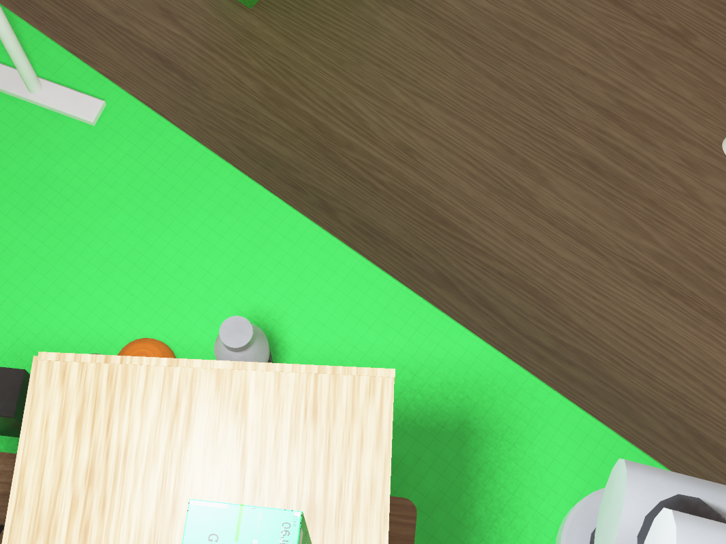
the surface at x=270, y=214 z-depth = 114.1 centimetres
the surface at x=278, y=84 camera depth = 206.2 centimetres
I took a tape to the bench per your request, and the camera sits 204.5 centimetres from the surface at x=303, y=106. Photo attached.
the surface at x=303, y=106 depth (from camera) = 204.5 centimetres
